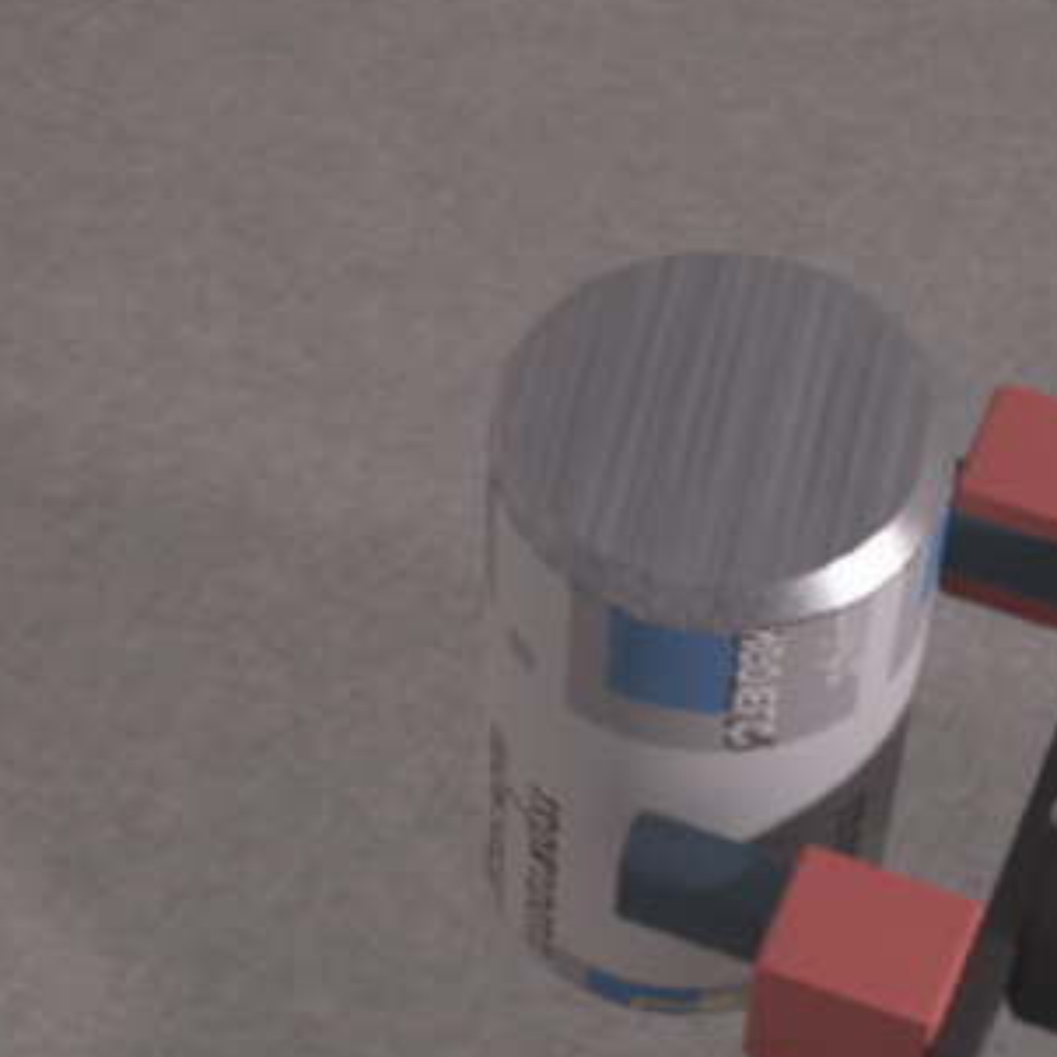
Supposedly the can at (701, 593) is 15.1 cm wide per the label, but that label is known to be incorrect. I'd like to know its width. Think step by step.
Depth ~ 58.0 cm
Edges: (488, 630), (922, 636)
Span in the image = sqrt((922 - 488)**2 + (636 - 630)**2) = 434 px
Focal length ~ 3980 px
Real span = depth * span in the image / focal length = 58.0 * 434 / 3980 = 6.3 cm
